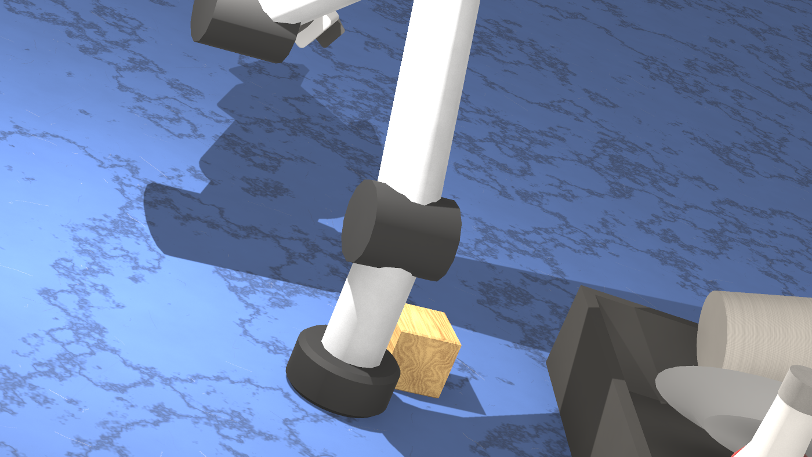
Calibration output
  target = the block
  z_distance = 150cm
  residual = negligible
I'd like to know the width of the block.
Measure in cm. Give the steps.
Depth ~ 150.0 cm, as given
Endpoints: (390, 338), (452, 364)
Size in pixels = sqrt((452 - 390)**2 + (364 - 338)**2) = 67 px
Focal length ~ 2020 px
Actual size = depth * size in pixels / focal length = 150.0 * 67 / 2020 = 5.0 cm
